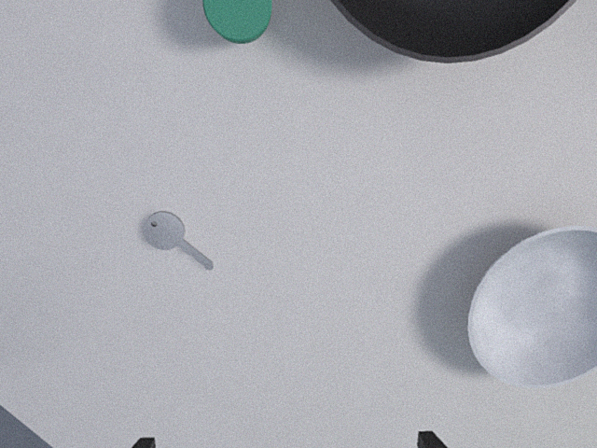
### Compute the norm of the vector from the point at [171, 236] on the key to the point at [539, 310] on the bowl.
About 0.276 m

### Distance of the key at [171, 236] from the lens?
About 0.296 m

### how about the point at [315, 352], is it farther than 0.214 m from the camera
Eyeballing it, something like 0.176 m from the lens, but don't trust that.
Yes

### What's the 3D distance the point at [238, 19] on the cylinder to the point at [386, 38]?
About 0.079 m

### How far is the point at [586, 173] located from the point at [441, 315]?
About 0.141 m

